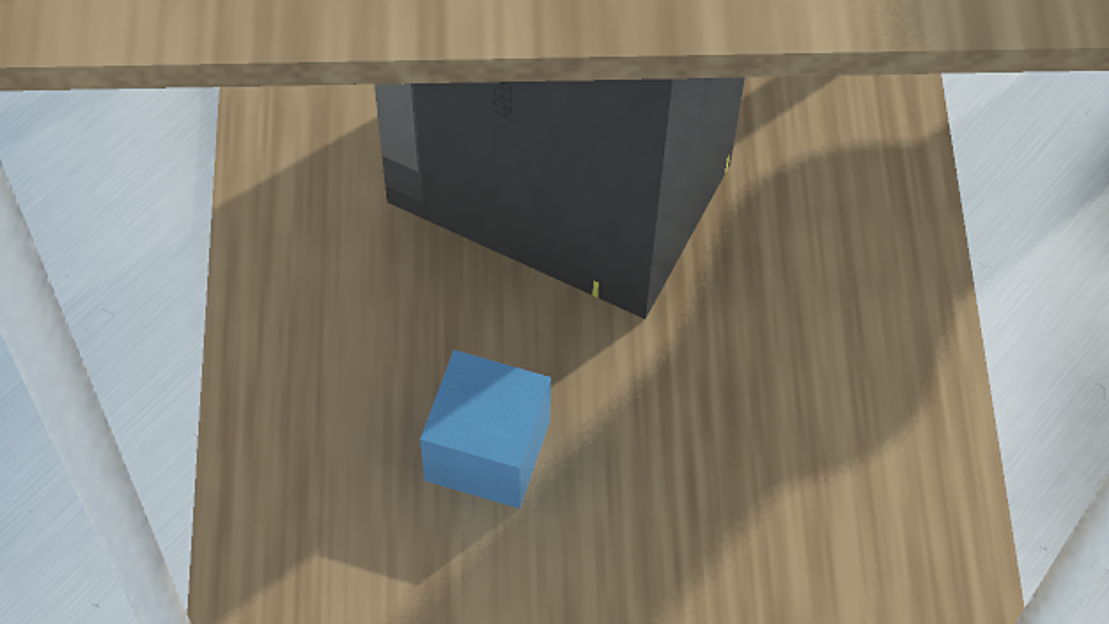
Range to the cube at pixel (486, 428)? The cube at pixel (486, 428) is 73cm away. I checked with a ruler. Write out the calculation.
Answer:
Depth ≈ 73.0 cm (your figure)
Answer: 73.0 cm
